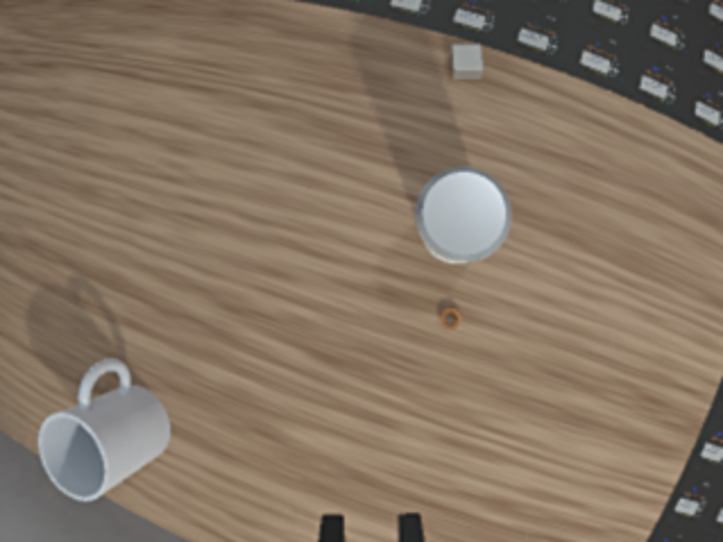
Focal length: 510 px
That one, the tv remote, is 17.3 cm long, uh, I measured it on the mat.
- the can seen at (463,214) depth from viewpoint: 26.8 cm
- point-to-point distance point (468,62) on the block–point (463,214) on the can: 17.5 cm
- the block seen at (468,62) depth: 37.4 cm
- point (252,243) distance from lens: 42.5 cm
